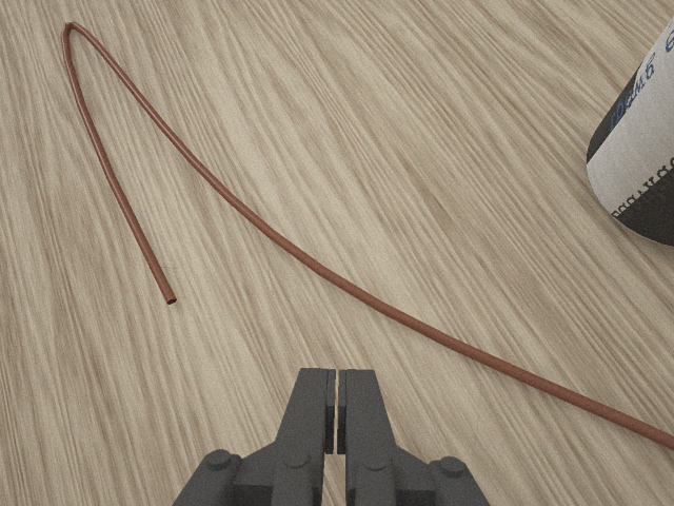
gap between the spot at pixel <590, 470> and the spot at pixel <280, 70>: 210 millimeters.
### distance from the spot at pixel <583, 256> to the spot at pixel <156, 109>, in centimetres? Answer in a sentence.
In the real scene, the spot at pixel <583, 256> and the spot at pixel <156, 109> are separated by 21 centimeters, point to point.

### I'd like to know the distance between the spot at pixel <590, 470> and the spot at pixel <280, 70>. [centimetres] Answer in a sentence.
Measured in 3D, the distance from the spot at pixel <590, 470> to the spot at pixel <280, 70> is 21 centimeters.

